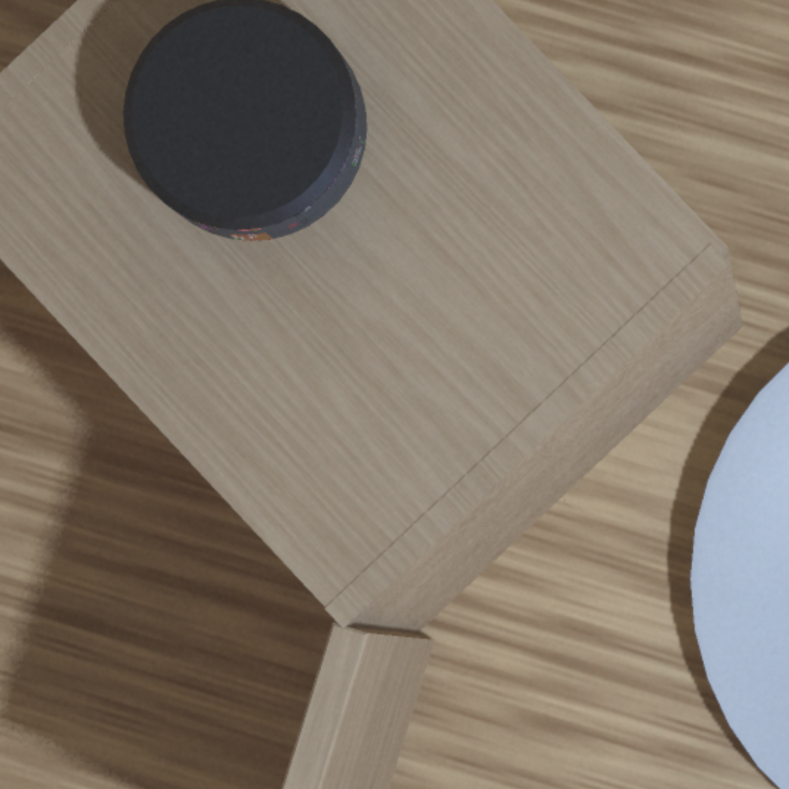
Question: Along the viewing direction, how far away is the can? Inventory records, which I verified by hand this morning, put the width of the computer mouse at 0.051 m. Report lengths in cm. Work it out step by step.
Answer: Real size ≈ 8.8 cm
Edges: (158, 32), (332, 206)
Size in the image = √((332 - 158)² + (206 - 32)²) = 246 px
Focal length ≈ 2920 px
Distance from the camera = focal length × real size / size in the image = 2920 × 8.8 / 246 = 104.5 cm
